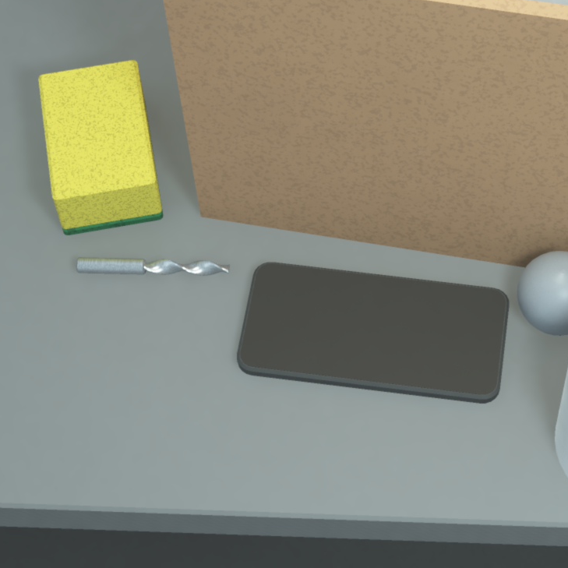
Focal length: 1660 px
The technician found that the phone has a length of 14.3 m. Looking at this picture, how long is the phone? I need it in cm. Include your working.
14.3 m can't be right, so I'll go by the picture.
Distance ≈ 90.5 cm
Endpoints: (244, 316), (504, 347)
Span in the image = √((504 − 244)² + (347 − 316)²) = 262 px
Real span = distance × span in the image / focal length = 90.5 × 262 / 1660 = 14.3 cm
